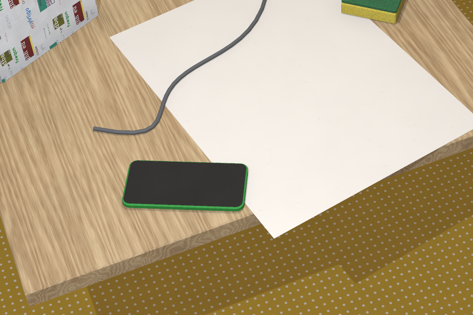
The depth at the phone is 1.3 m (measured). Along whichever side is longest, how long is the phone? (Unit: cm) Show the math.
Distance ~ 130.0 cm, as given
Edge pixels: (125, 183), (246, 187)
Size in the image = sqrt((246 - 125)**2 + (187 - 183)**2) = 121 px
Focal length ~ 1020 px
Real size = distance * size in the image / focal length = 130.0 * 121 / 1020 = 15.4 cm
